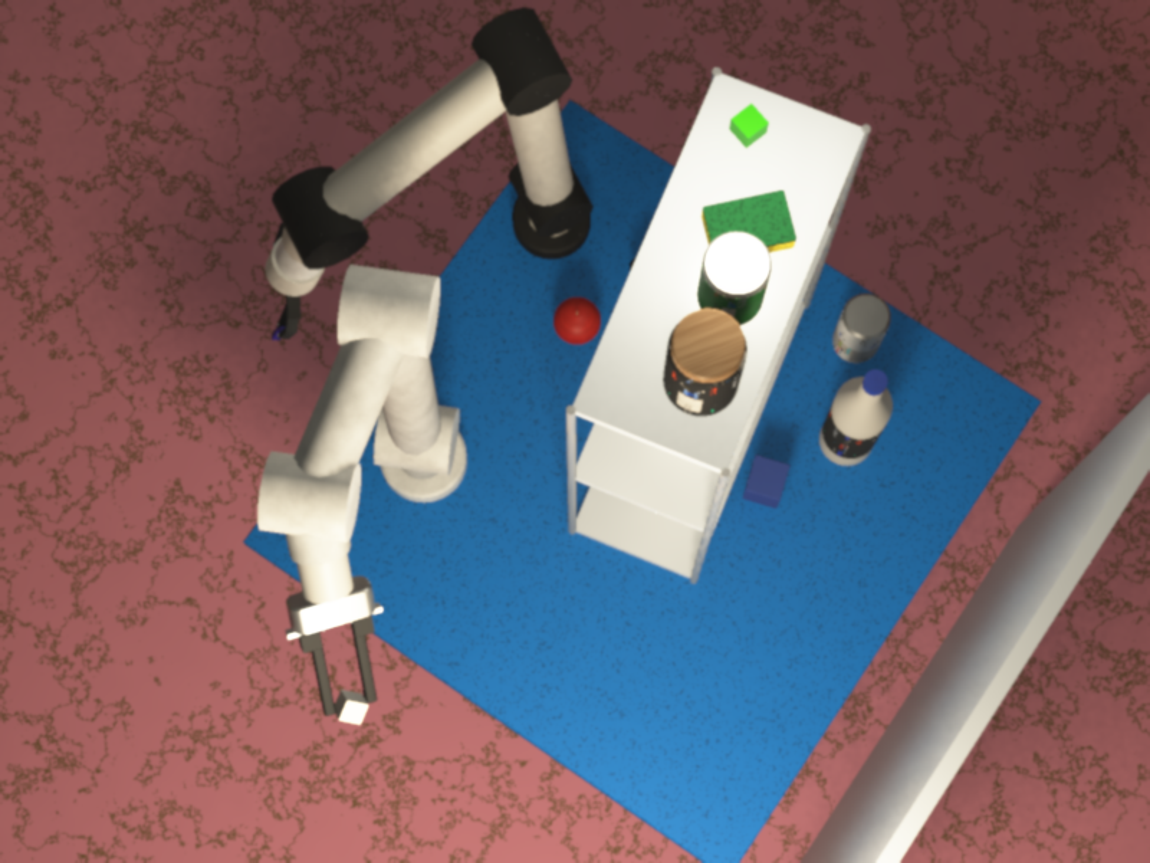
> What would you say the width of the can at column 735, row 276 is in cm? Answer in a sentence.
For the can at column 735, row 276, the width is 7 cm.
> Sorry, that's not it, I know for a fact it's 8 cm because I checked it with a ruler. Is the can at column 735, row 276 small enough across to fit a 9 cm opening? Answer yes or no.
Yes.
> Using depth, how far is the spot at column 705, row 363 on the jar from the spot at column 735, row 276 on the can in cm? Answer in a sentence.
The vector from the spot at column 705, row 363 on the jar to the spot at column 735, row 276 on the can has a length of 13 cm.
